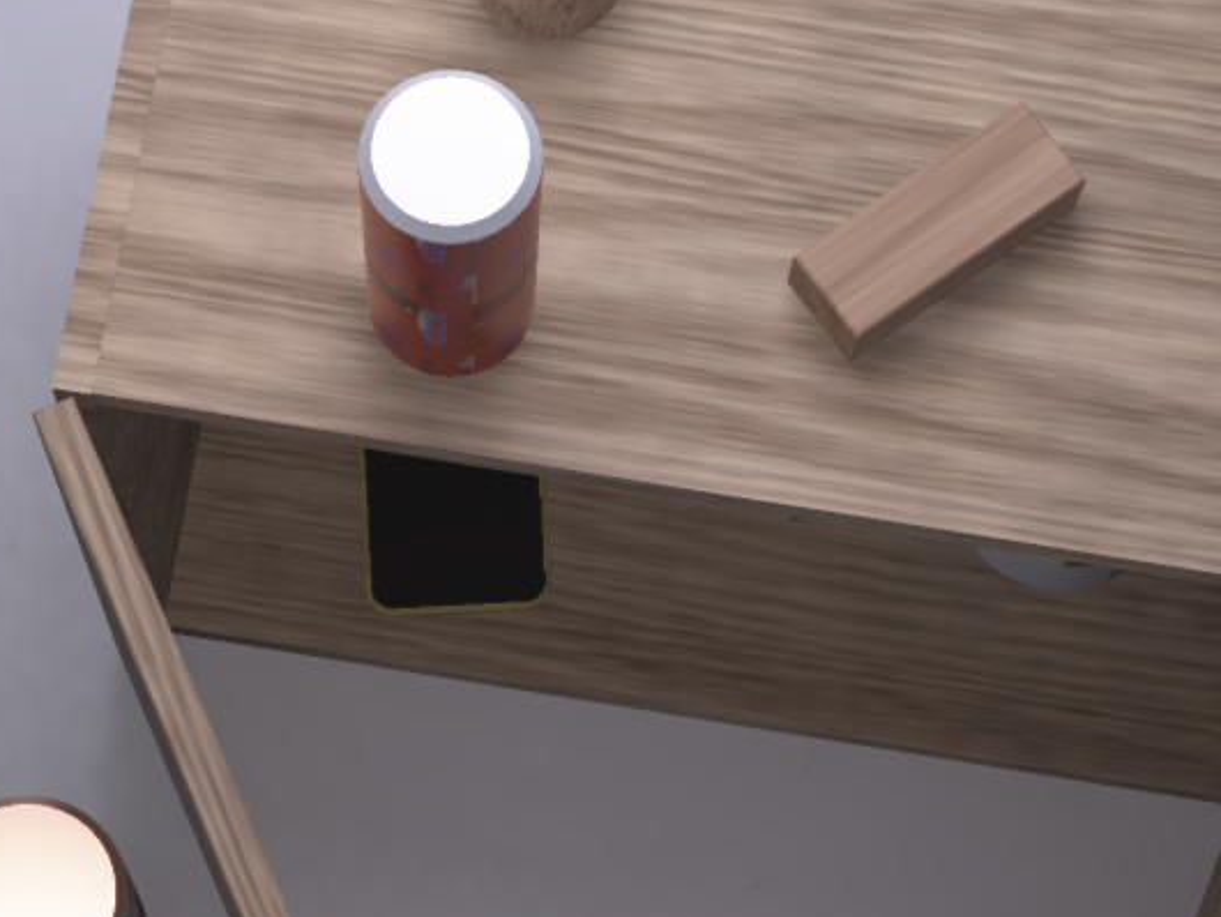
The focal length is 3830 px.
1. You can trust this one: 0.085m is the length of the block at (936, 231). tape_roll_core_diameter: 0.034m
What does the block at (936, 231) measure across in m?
0.033m
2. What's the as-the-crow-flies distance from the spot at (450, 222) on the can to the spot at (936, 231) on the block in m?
0.172m
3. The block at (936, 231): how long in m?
0.085m
